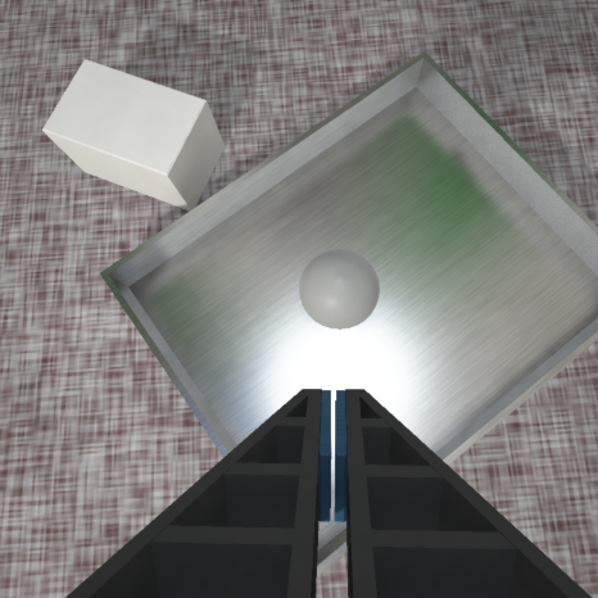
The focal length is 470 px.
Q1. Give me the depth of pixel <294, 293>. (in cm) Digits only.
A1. 25.5

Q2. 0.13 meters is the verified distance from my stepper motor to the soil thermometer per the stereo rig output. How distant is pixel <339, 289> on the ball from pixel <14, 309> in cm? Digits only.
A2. 18.2

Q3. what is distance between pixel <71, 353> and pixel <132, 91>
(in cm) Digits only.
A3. 14

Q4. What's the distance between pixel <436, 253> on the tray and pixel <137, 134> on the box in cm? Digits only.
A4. 16.6

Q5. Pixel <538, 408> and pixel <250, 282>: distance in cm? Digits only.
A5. 16.3

